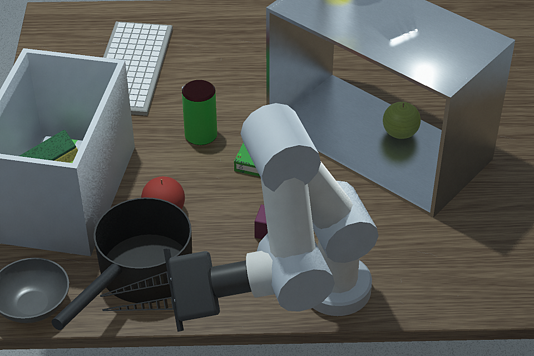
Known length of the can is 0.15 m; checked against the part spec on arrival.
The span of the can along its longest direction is 0.15 m.
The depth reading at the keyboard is 2.77 m.
